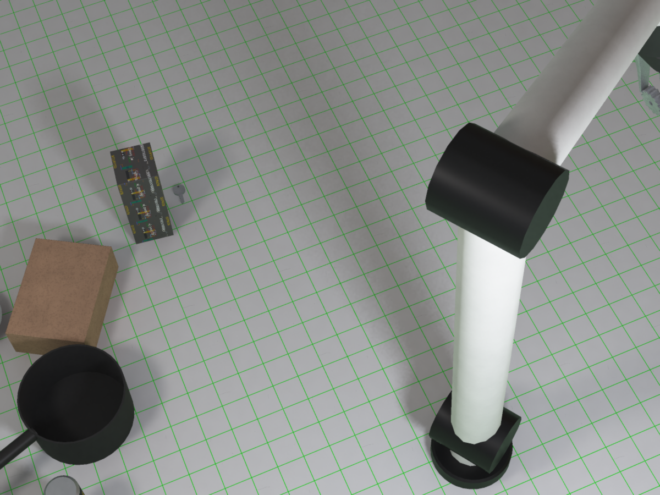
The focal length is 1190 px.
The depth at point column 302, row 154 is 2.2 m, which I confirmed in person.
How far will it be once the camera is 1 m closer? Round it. 1.2 m
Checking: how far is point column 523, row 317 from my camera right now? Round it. 2.01 m
